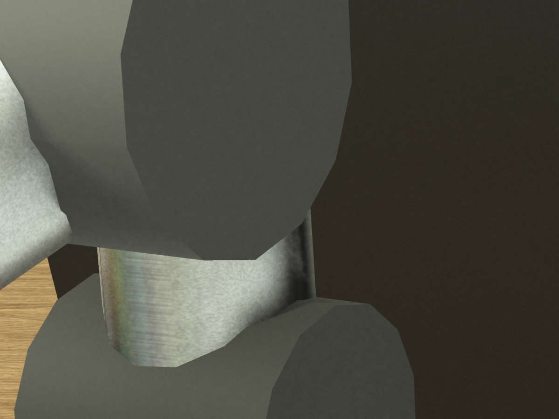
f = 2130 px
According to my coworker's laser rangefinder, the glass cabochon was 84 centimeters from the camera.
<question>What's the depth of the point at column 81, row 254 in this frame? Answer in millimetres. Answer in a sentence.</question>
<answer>It's about 1479 millimetres away.</answer>
